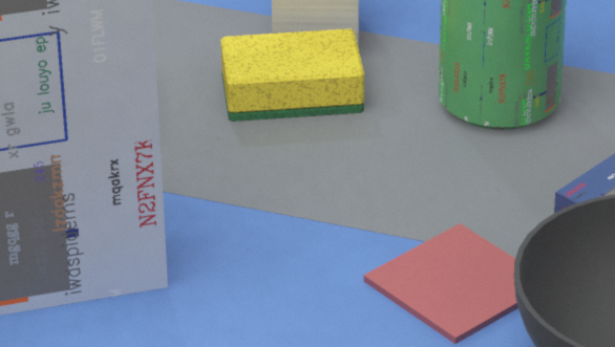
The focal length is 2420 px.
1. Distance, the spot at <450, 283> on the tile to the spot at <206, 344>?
Approx. 0.15 meters.
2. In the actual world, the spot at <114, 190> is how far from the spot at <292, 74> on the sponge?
Approx. 0.21 meters.
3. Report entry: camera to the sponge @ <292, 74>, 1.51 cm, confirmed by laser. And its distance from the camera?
Roughly 1.51 meters. The 1.51 cm figure must have the wrong number or unit.
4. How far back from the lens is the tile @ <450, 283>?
Approx. 1.38 meters.
